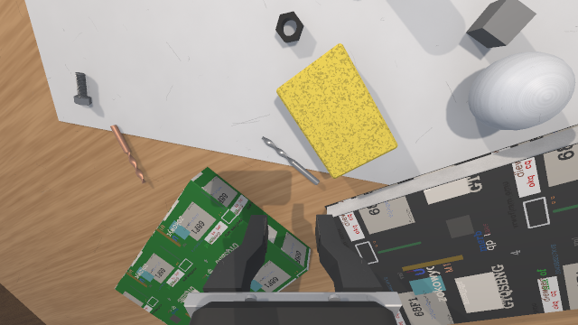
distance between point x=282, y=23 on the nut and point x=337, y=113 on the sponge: 8.4 centimeters
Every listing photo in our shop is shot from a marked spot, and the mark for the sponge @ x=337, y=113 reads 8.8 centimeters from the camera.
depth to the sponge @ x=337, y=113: 8.8 centimeters
